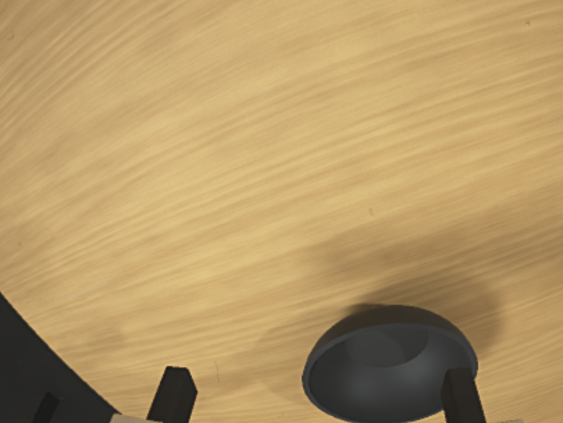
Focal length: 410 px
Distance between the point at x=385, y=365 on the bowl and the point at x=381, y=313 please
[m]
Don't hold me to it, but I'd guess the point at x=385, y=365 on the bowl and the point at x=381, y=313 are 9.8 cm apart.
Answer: About 0.066 metres
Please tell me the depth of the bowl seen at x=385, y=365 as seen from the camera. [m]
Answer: About 0.216 metres
